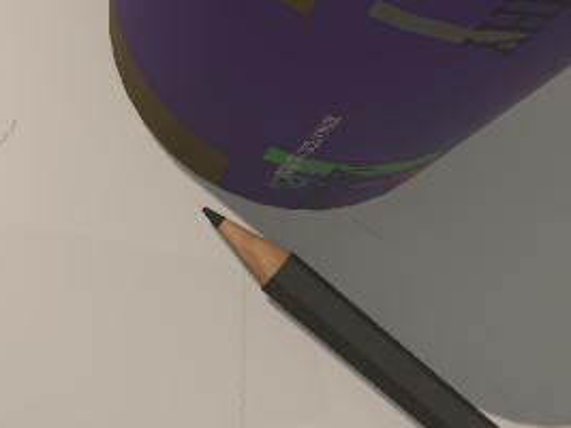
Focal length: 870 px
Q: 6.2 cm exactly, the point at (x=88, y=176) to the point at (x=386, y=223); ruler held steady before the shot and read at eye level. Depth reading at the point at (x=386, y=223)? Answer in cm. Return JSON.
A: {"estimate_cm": 18.8}
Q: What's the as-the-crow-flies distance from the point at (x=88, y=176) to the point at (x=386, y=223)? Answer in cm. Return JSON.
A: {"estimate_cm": 6.2}
